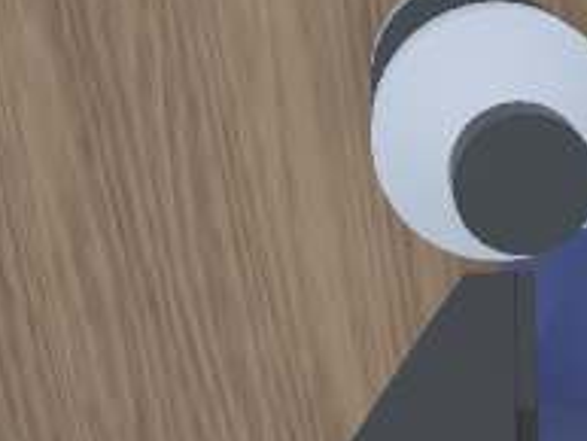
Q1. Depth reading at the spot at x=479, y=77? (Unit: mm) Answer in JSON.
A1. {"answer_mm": 235}

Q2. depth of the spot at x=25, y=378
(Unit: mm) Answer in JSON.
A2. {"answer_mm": 392}

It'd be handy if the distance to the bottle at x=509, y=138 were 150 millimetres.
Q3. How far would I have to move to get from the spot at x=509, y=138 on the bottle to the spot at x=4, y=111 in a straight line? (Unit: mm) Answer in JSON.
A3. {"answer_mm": 201}

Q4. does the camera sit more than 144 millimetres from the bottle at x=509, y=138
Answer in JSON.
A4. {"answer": true}

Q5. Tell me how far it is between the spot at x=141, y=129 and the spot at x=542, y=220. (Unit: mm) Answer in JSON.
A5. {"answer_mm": 178}

